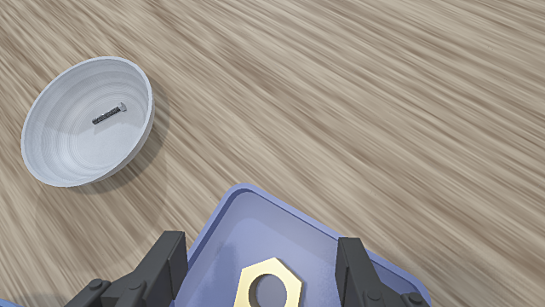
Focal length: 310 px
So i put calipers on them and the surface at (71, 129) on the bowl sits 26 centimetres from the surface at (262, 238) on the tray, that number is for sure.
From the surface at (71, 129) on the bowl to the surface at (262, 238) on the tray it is 26 centimetres.
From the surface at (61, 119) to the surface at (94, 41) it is 12.8 centimetres.
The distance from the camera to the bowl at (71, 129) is 35.5 centimetres.
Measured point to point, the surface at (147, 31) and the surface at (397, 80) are 31.5 centimetres apart.
